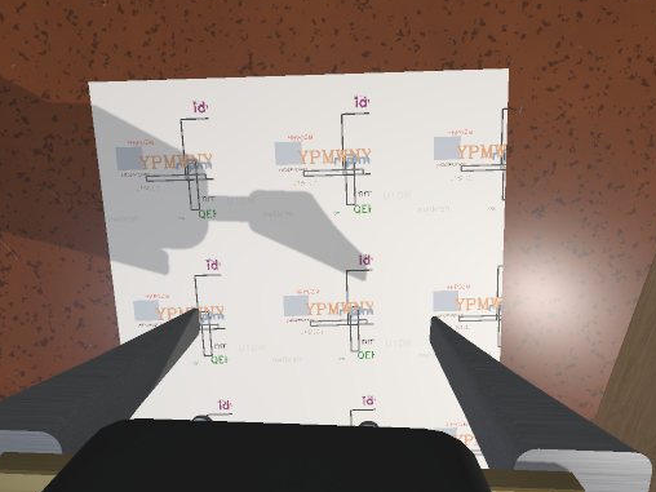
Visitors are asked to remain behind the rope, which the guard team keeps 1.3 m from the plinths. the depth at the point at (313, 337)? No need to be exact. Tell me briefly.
Depth: 0.23 m.
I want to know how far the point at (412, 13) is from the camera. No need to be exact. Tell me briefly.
Approximately 0.19 m.
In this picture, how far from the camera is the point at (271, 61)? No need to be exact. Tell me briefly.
Roughly 0.2 m from the viewpoint.
